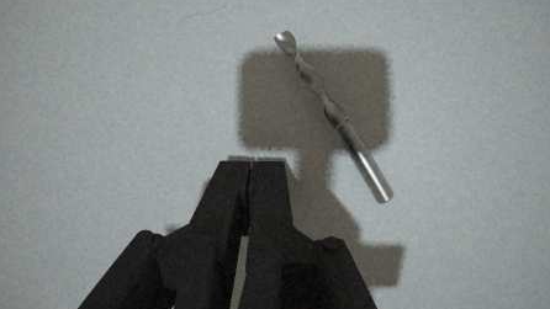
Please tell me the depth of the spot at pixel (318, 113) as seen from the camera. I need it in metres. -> 0.12 m.
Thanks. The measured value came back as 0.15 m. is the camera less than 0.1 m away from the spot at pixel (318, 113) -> Nope.
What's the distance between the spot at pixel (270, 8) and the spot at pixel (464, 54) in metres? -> 0.11 m.
